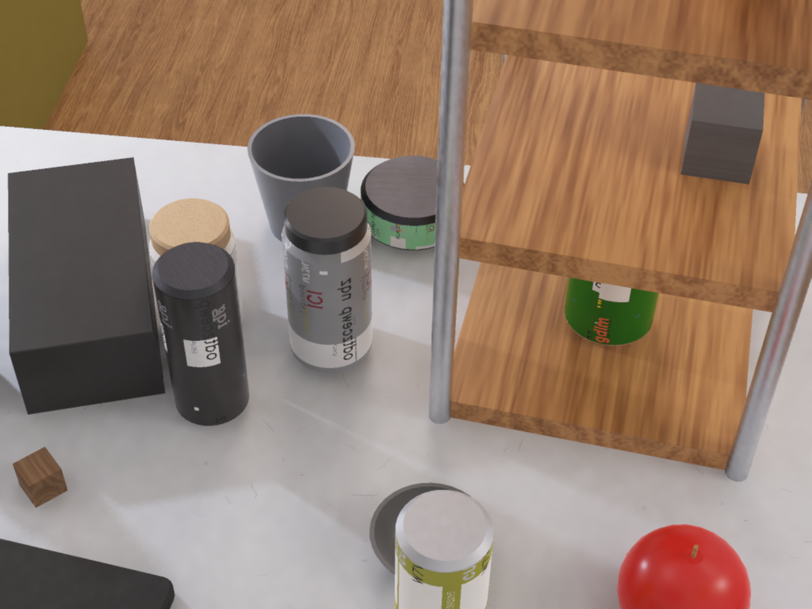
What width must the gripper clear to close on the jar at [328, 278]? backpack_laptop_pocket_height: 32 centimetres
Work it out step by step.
Depth ≈ 90.5 cm
Opposite edges: (285, 280), (371, 278)
Size in pixels = √((371 − 285)² + (280 − 278)²) = 86 px
Focal length ≈ 1310 px
True size = depth × size in pixels / focal length = 90.5 × 86 / 1310 = 5.9 cm
